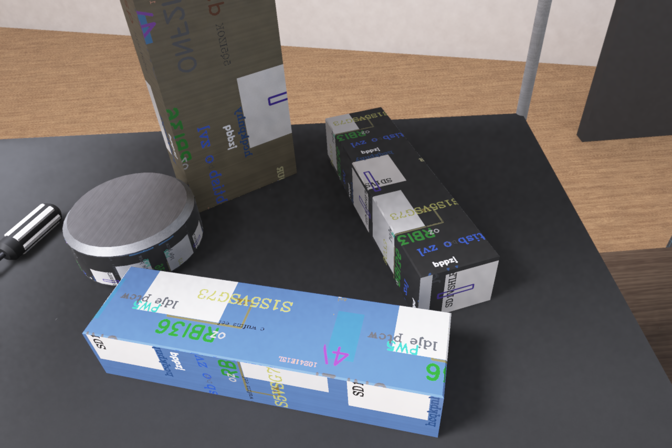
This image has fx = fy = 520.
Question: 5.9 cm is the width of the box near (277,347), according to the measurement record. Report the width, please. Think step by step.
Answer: Actual size = 5.9 cm (given)
No estimate is needed, so the answer is 5.9 cm.
